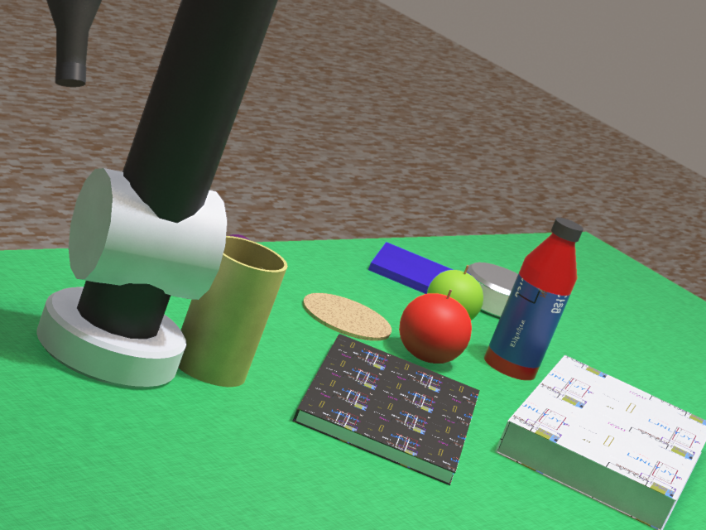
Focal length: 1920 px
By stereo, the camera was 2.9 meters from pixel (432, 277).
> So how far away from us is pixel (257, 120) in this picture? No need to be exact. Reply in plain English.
Seen from the camera, pixel (257, 120) lies at a depth of 7.2 meters.
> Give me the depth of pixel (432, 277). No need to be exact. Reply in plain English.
Relative to the camera, pixel (432, 277) sits at a depth of 2.9 meters.
